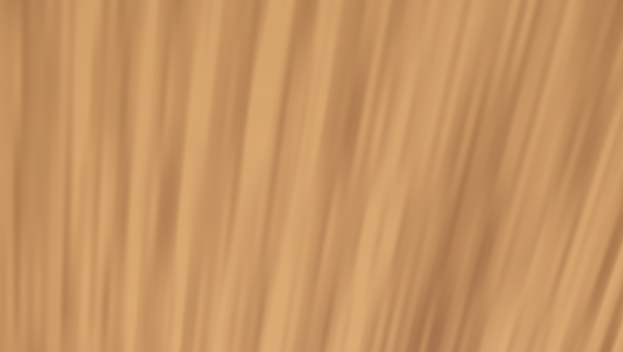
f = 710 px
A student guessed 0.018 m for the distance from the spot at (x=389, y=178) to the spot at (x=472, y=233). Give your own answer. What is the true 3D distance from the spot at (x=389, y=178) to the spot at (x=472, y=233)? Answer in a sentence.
The 3D distance between the spot at (x=389, y=178) and the spot at (x=472, y=233) comes to 0.026 m.
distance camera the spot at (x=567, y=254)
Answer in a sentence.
The scene depth at the spot at (x=567, y=254) is 0.187 m.
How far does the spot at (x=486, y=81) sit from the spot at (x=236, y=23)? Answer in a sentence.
Between the spot at (x=236, y=23) and the spot at (x=486, y=81), the distance is 0.06 m.
